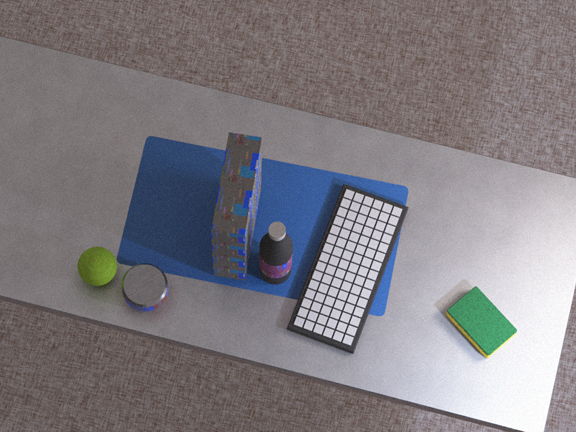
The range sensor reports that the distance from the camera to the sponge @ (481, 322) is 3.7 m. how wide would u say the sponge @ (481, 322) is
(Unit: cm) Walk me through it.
Depth = 370.0 cm (your figure)
Endpoints: (466, 336), (496, 307)
Size in pixels = sqrt((496 - 466)^2 + (336 - 307)^2) = 42 px
Focal length: about 1860 px
Physical size = depth * size in pixels / focal length = 370.0 * 42 / 1860 = 8.4 cm
